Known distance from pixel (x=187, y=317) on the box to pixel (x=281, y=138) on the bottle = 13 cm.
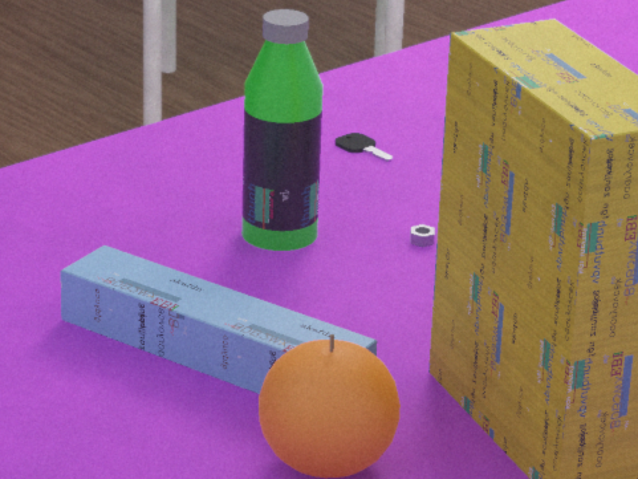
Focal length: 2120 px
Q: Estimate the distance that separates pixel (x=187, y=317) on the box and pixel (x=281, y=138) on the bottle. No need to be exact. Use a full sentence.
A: Taking depth into account, pixel (x=187, y=317) on the box and pixel (x=281, y=138) on the bottle are 13 cm apart.
